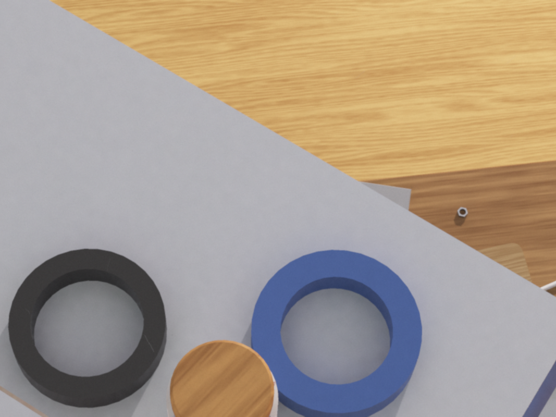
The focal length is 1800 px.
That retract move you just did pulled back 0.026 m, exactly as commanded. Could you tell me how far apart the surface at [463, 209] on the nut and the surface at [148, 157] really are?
0.66 m
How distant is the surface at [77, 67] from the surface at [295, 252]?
0.21 m
